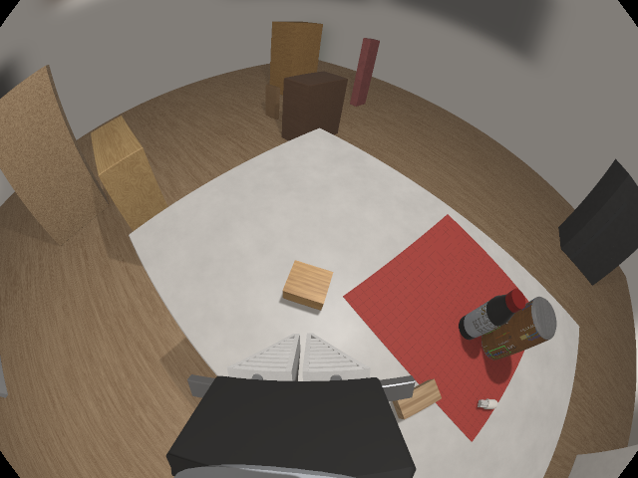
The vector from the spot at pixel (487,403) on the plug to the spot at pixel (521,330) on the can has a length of 13 centimeters.
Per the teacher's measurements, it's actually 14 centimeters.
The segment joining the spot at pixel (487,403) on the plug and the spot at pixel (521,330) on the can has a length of 14 centimeters.
